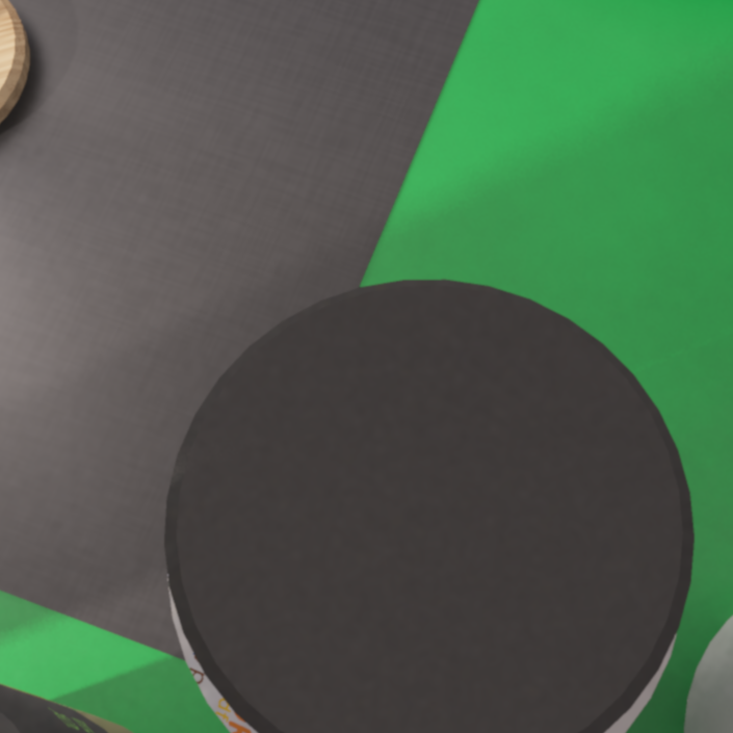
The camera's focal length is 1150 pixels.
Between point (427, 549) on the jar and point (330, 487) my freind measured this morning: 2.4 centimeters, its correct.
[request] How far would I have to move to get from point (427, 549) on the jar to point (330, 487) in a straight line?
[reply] 2.4 centimeters
